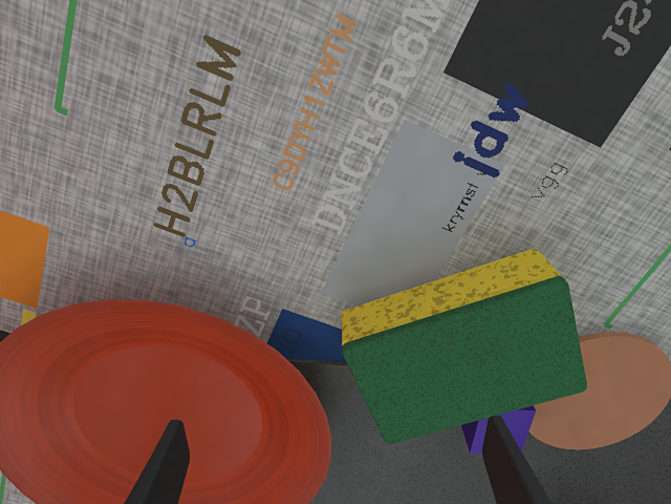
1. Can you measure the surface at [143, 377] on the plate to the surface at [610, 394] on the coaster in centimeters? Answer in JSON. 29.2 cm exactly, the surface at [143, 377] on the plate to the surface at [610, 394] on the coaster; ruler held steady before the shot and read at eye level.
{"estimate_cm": 29.2}
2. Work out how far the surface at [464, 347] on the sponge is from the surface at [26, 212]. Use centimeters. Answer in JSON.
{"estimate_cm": 23.7}
